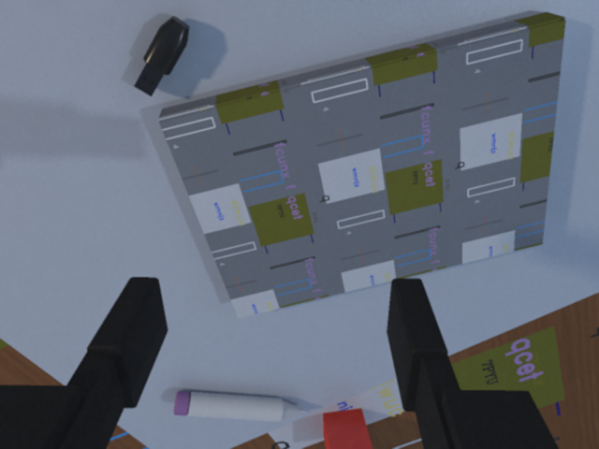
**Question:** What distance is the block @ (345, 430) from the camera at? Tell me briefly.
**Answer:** The camera is separated from the block @ (345, 430) by 338 millimetres.

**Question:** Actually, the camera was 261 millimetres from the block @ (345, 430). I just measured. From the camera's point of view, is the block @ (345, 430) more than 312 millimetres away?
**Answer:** nope

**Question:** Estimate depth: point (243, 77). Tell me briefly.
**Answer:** Along the camera's viewing axis, point (243, 77) is 161 millimetres out.

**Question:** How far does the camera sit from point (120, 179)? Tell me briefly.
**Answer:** Point (120, 179) sits 176 millimetres from the camera.

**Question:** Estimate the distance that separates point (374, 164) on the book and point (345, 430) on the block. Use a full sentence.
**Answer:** The vector from point (374, 164) on the book to point (345, 430) on the block has a length of 164 millimetres.

